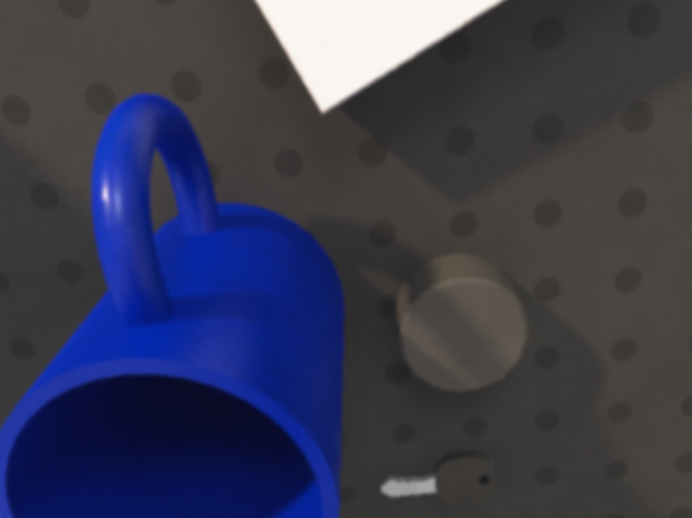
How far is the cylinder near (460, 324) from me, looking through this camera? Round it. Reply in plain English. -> Estimated at 0.19 metres.
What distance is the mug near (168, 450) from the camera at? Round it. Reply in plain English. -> I'd estimate 0.19 metres.
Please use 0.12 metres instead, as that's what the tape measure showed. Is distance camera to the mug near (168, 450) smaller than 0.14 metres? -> yep
